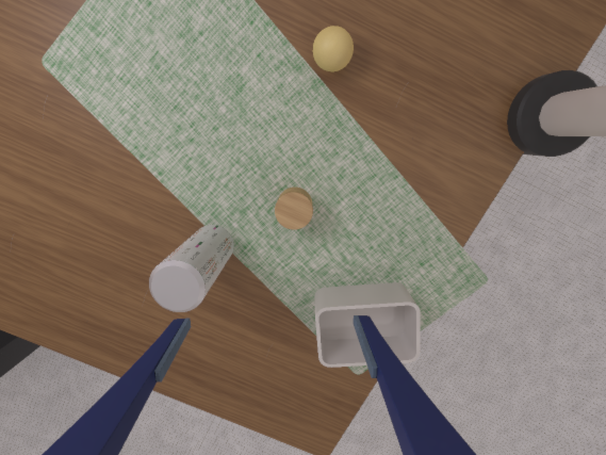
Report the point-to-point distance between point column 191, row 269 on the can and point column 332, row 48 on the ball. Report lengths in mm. 256
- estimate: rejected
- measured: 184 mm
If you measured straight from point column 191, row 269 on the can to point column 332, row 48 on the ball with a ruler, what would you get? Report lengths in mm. 184
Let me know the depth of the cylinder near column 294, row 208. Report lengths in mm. 272
